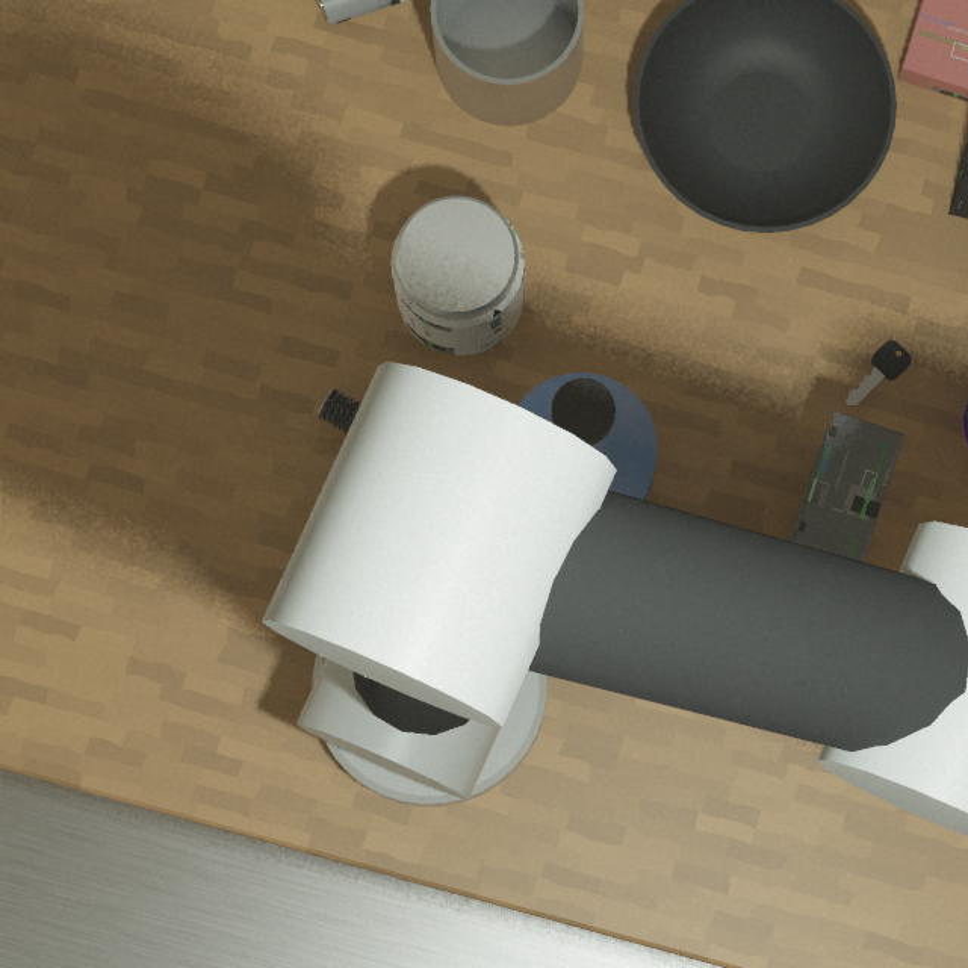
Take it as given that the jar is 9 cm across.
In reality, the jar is 9 cm wide.
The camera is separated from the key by 279 cm.
